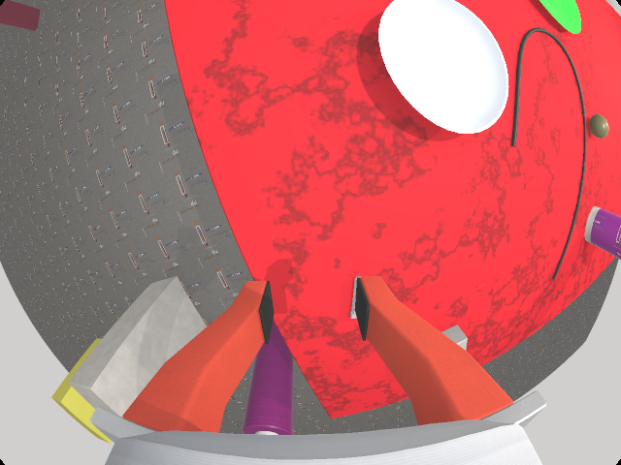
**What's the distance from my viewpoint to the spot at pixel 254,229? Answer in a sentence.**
Relative to the camera, the spot at pixel 254,229 sits at a depth of 0.205 meters.

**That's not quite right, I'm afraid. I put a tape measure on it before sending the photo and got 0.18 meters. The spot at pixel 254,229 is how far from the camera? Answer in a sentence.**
The z-distance from the camera to the spot at pixel 254,229 is 0.18 meters.

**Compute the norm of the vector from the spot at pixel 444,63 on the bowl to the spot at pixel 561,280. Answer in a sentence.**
From the spot at pixel 444,63 on the bowl to the spot at pixel 561,280 it is 0.372 meters.

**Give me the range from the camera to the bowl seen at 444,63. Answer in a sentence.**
The depth at the bowl seen at 444,63 is 0.135 meters.

